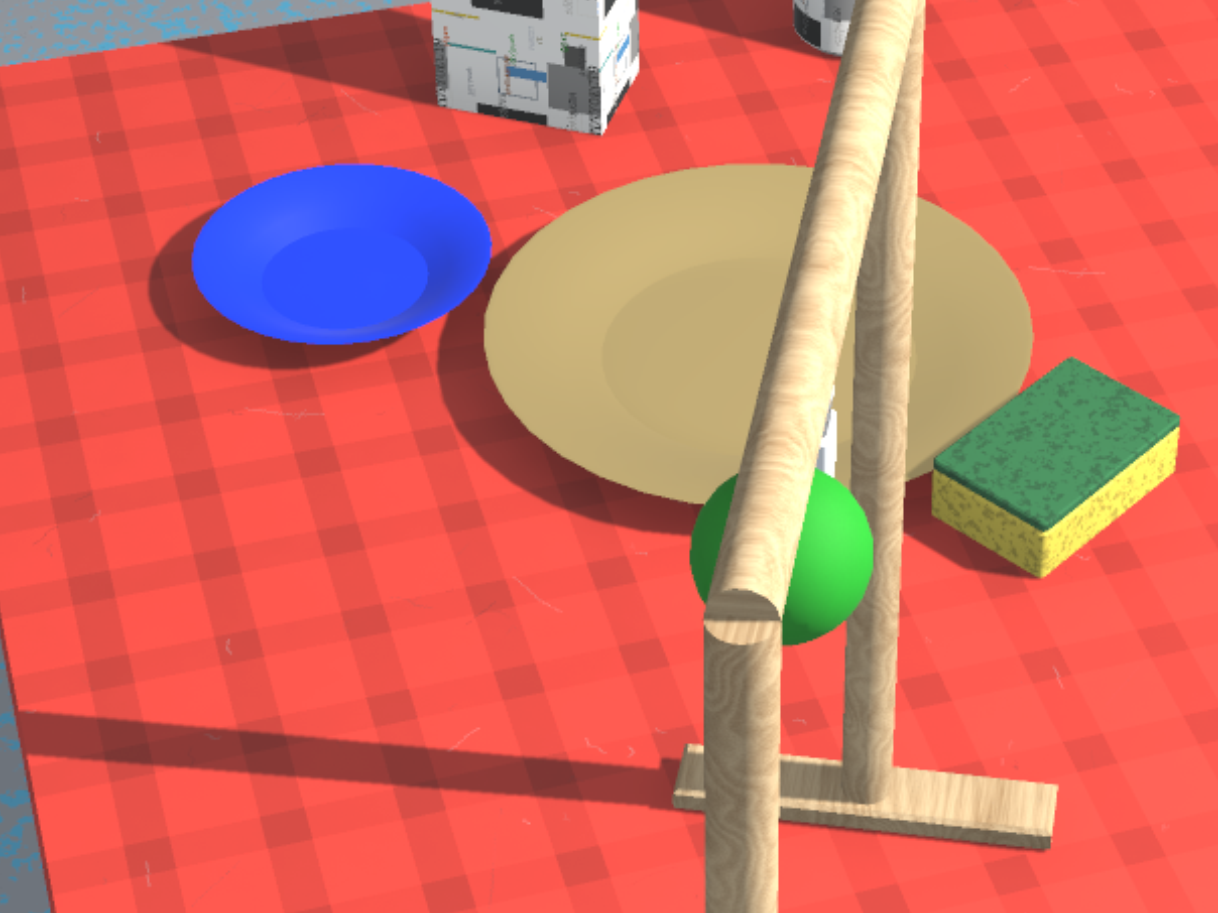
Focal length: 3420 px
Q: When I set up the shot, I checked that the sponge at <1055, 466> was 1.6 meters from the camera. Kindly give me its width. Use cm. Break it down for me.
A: Depth = 160.0 cm, as given
Endpoints: (1006, 405), (1104, 525)
Span in pixels = sqrt((1104 - 1006)**2 + (525 - 405)**2) = 155 px
True span = depth * span in pixels / focal length = 160.0 * 155 / 3420 = 7.3 cm
